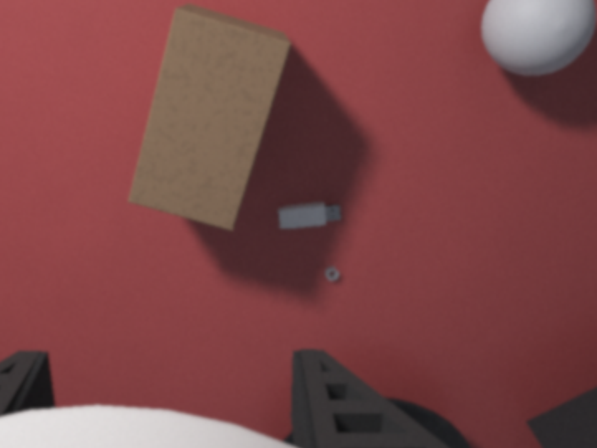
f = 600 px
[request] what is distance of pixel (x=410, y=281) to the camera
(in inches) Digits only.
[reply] 20
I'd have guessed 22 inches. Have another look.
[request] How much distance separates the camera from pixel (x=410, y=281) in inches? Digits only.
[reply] 20
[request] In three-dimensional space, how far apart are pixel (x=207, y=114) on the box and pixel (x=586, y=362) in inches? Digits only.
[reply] 16
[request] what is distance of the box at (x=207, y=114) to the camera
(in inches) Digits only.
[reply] 14
